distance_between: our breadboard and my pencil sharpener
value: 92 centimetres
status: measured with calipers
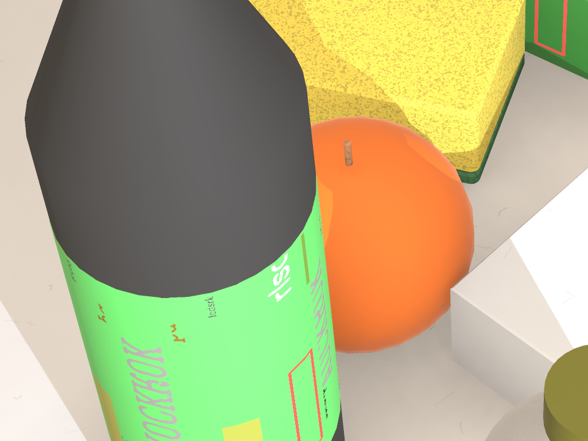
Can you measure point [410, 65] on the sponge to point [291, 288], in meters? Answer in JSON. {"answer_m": 0.198}
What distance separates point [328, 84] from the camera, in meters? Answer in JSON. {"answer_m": 0.728}
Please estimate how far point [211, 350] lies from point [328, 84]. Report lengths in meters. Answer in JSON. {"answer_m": 0.2}
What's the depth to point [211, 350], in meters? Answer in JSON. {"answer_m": 0.552}
